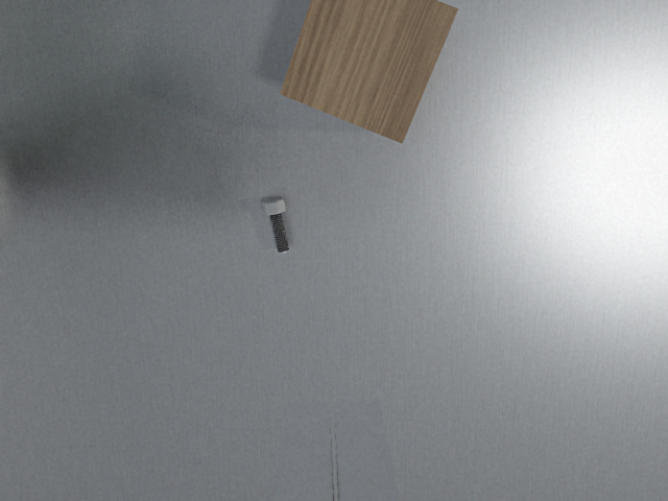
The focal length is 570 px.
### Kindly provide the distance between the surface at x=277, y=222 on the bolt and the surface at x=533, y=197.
11.8 centimeters.

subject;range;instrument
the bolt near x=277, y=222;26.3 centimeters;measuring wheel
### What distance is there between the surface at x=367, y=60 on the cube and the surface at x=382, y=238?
9.1 centimeters.

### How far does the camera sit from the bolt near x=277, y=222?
26.3 centimeters.

